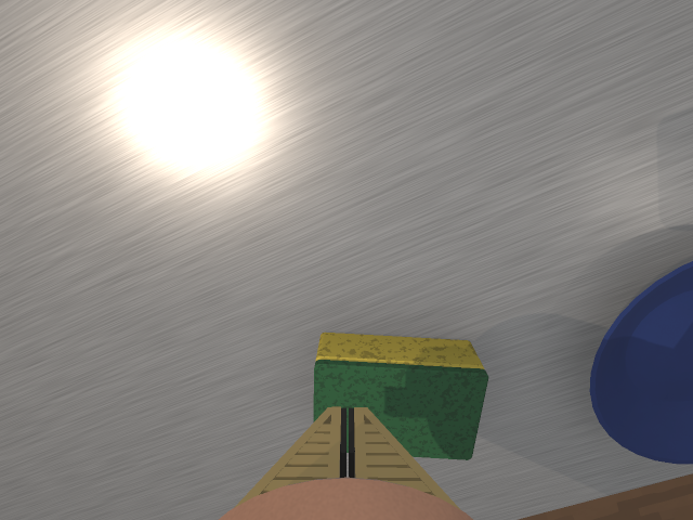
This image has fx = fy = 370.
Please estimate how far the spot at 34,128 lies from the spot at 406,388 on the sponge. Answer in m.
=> About 0.243 m.
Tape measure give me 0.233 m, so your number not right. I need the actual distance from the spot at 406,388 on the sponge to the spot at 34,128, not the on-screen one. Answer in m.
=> 0.233 m.
